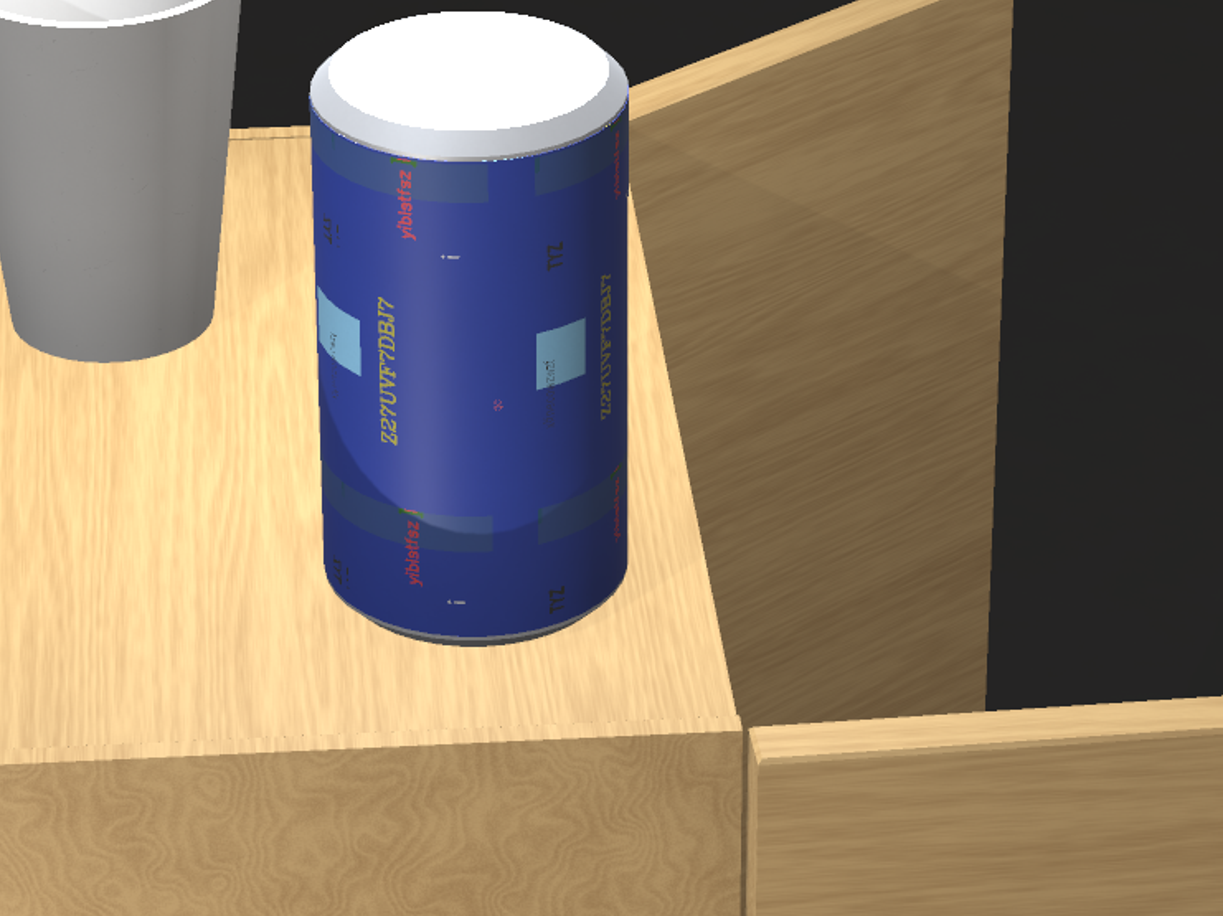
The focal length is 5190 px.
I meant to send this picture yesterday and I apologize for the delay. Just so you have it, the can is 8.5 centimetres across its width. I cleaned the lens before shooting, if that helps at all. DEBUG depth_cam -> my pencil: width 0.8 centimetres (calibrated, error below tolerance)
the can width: 8.5 centimetres
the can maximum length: 17.5 centimetres
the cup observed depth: 154.4 centimetres
